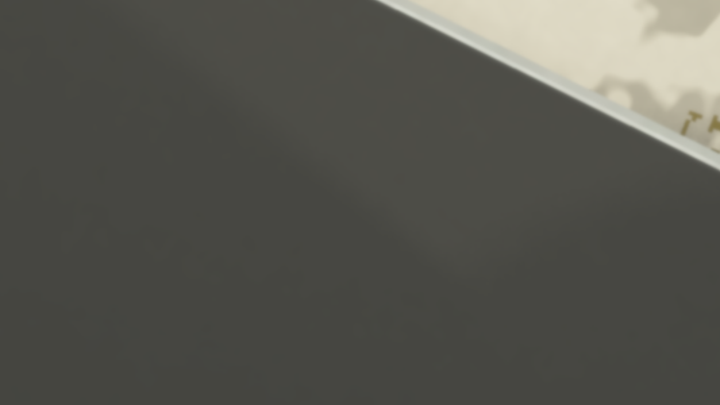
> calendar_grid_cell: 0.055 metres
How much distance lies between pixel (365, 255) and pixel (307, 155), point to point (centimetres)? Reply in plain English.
Estimated: 1.2 cm.
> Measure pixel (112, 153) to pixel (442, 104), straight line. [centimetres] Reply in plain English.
My estimate is 3.3 cm.
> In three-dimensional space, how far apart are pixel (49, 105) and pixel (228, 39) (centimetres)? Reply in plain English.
1.9 cm or so.
